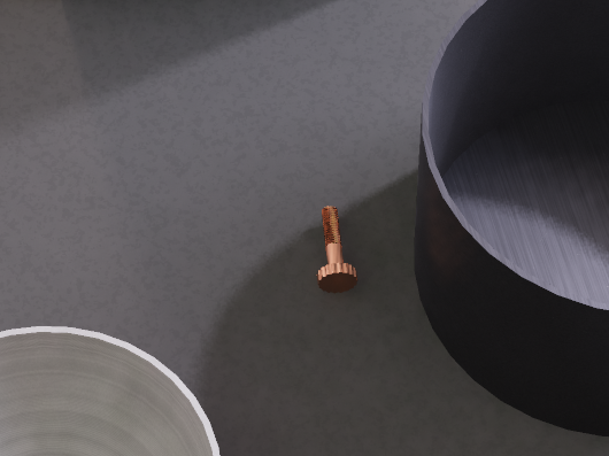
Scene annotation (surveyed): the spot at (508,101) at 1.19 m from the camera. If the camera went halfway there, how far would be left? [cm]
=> 59.5 centimetres
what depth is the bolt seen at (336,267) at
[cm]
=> about 113.8 centimetres
